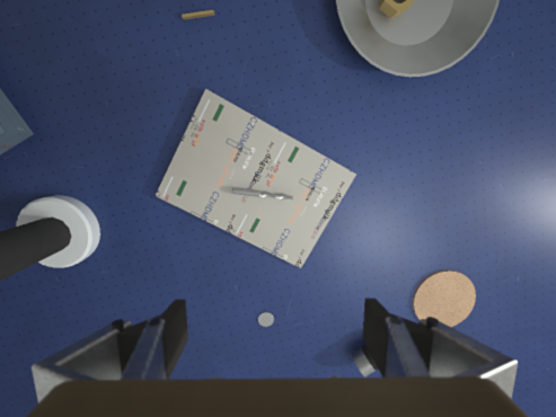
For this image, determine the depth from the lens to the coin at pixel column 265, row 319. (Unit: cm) About 39.6 centimetres
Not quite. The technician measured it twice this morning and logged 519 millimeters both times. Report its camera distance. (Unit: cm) 51.9 centimetres
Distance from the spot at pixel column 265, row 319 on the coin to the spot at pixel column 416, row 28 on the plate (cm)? About 54.7 centimetres
